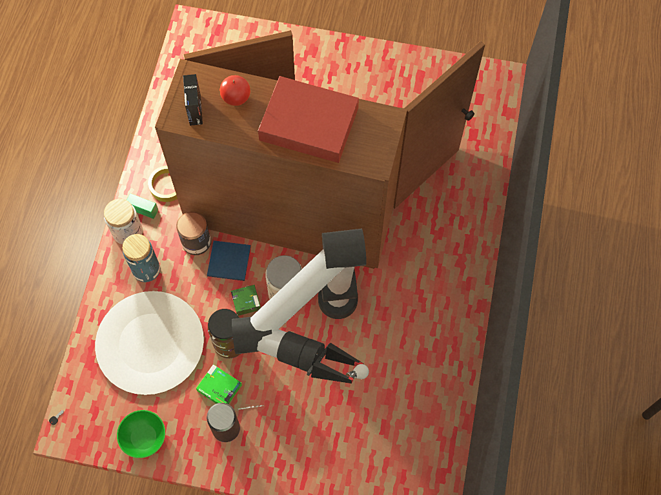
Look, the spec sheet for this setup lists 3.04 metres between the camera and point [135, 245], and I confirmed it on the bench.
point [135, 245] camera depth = 3.04 metres
